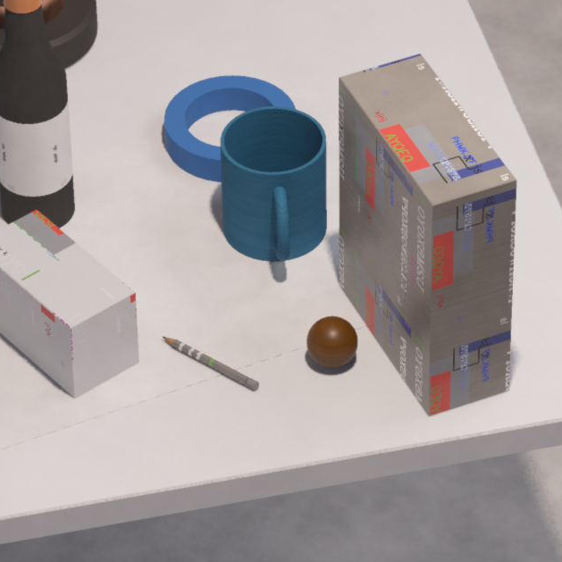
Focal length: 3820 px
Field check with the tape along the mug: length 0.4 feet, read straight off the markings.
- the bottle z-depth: 9.7 feet
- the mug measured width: 0.3 feet
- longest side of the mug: 0.4 feet
